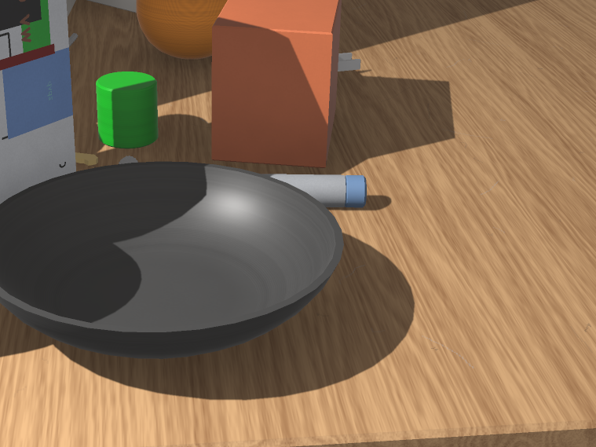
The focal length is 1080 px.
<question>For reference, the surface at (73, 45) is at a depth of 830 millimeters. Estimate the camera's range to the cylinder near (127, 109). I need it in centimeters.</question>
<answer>The depth of the cylinder near (127, 109) is 64 cm.</answer>
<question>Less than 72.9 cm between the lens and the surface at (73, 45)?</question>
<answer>no</answer>
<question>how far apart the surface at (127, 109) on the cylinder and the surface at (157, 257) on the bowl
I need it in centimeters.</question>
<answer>A string stretched from the surface at (127, 109) on the cylinder to the surface at (157, 257) on the bowl would measure 14.9 cm.</answer>
